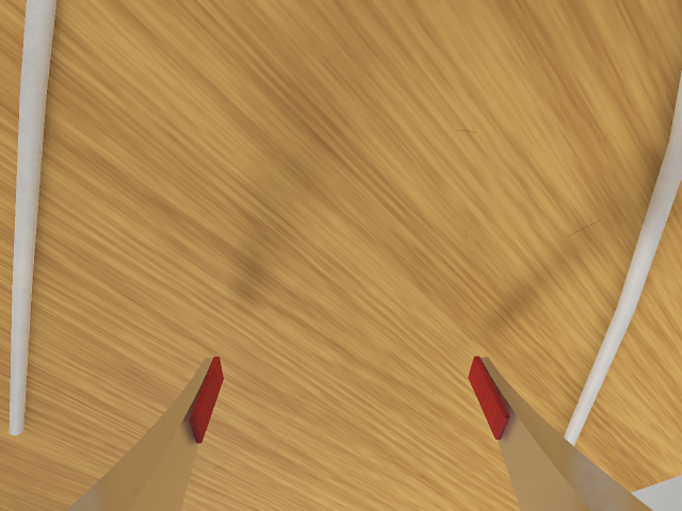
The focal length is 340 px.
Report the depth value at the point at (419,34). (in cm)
7.6 cm.
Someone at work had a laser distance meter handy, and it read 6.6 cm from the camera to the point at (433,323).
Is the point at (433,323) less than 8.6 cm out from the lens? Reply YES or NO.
YES.
